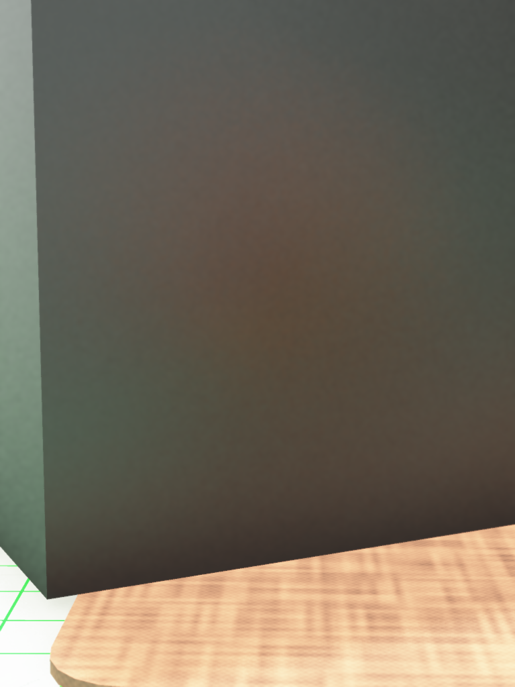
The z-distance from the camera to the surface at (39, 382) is 21.7 centimetres.
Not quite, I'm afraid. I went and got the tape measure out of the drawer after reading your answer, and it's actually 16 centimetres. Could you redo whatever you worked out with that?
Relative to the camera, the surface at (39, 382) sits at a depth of 16 centimetres.
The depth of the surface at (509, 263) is 19 centimetres.
